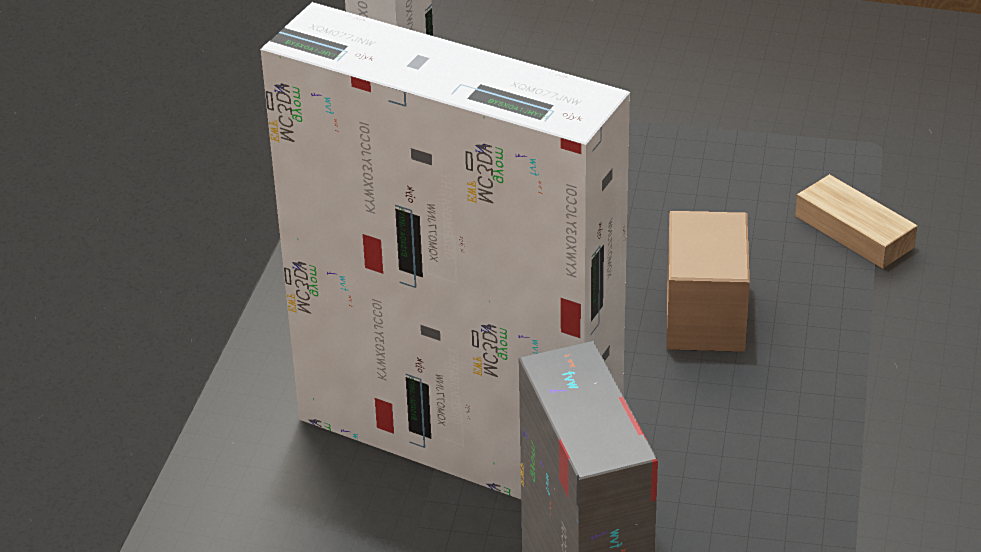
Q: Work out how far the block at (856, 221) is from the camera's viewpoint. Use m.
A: about 1.42 metres
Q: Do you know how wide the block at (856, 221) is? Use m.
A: about 0.04 metres
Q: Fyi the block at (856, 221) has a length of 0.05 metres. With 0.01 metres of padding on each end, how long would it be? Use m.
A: 0.07 metres
